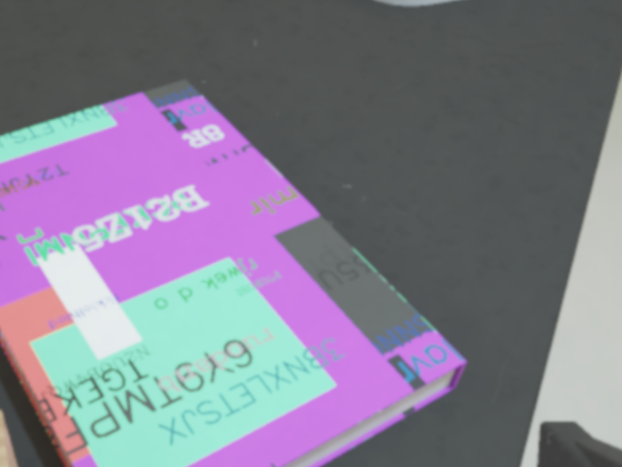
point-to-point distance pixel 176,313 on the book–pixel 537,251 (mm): 184
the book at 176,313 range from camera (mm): 317
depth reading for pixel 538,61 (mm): 525
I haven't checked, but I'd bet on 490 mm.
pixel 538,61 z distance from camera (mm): 525
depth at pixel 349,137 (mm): 446
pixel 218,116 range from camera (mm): 414
